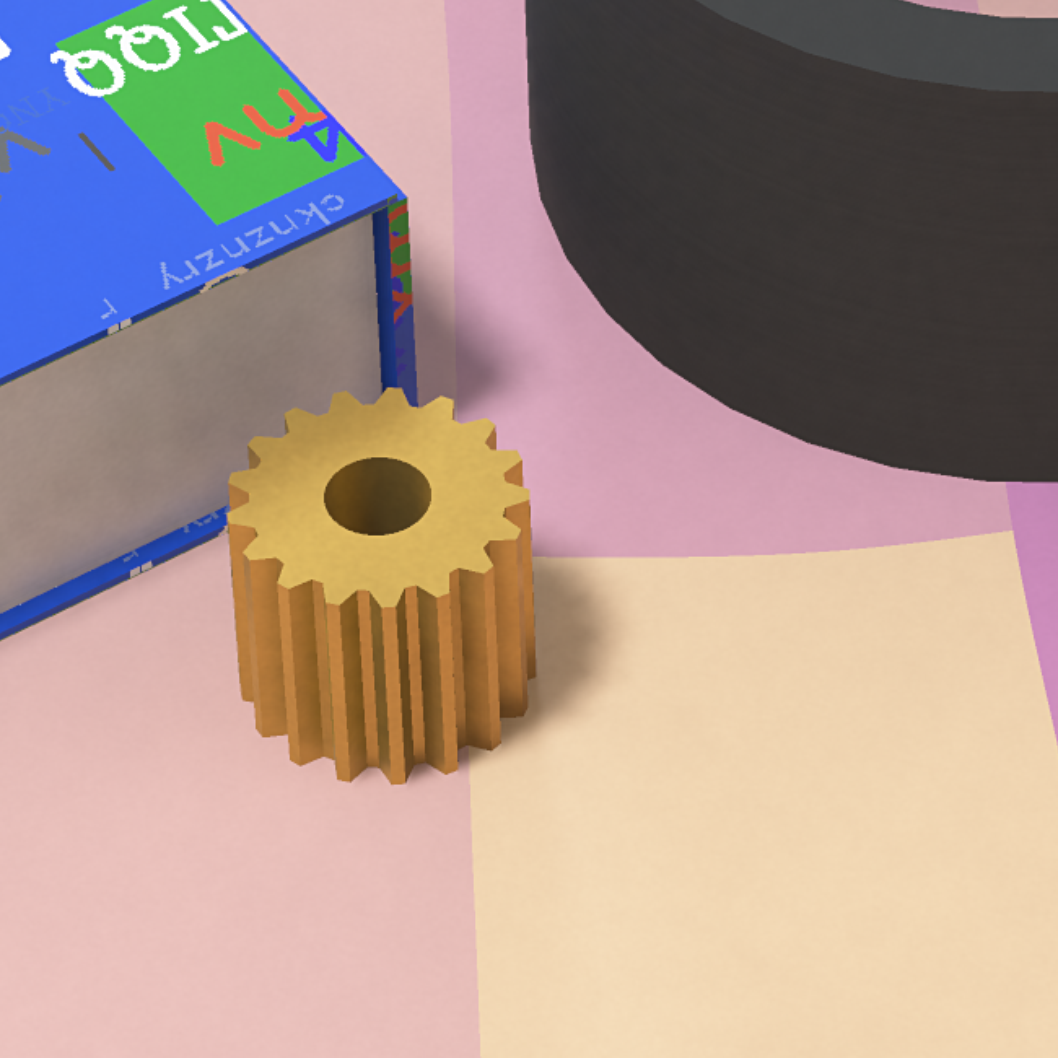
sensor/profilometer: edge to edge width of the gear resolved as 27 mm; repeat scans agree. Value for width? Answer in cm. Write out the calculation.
Real span = 2.7 cm (from the question)
So the width is 2.7 cm.
